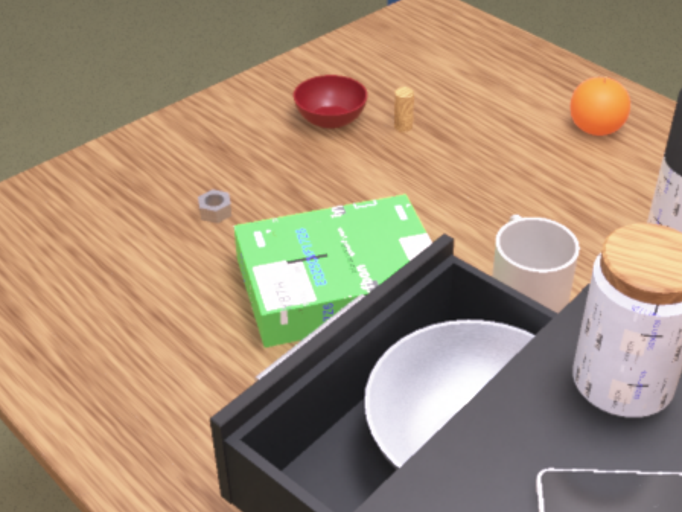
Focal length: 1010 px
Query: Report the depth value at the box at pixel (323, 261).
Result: 1132 millimetres.
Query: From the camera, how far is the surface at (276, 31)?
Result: 3365 millimetres.
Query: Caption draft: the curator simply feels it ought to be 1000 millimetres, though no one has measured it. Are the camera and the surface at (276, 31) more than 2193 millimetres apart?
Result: Yes.
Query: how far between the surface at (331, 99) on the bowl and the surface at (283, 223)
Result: 336 millimetres.
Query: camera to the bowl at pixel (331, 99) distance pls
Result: 1456 millimetres.
